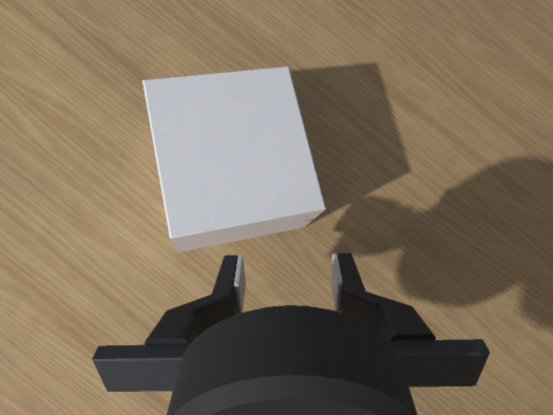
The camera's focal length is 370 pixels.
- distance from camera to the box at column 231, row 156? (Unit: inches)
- About 7.1 inches.
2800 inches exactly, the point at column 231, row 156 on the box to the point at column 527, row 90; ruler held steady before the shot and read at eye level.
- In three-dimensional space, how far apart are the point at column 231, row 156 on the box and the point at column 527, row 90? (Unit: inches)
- Roughly 9.7 inches. The 2800 inches figure must have the wrong number or unit.
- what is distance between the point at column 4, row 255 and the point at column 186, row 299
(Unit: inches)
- About 3.7 inches.
